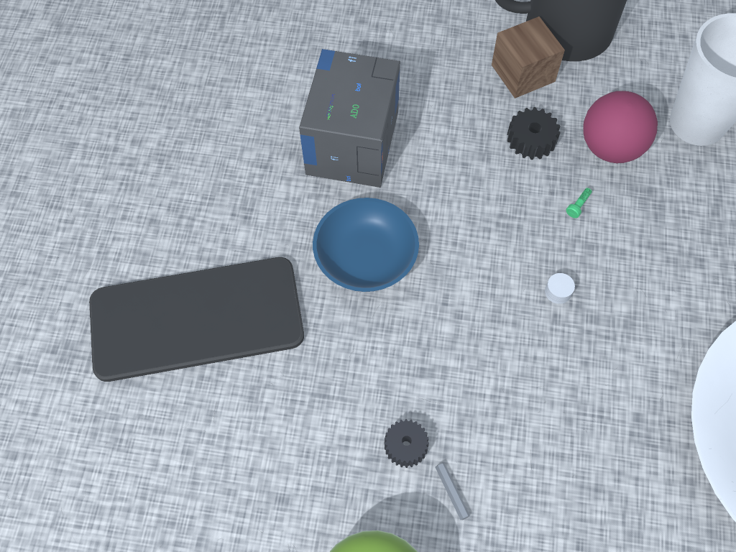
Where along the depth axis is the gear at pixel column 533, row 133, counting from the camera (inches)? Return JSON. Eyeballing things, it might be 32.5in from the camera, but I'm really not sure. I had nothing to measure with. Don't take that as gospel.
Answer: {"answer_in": 26.7}
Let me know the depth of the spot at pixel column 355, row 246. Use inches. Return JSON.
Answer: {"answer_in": 25.5}
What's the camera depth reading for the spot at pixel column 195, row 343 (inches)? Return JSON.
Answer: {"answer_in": 24}
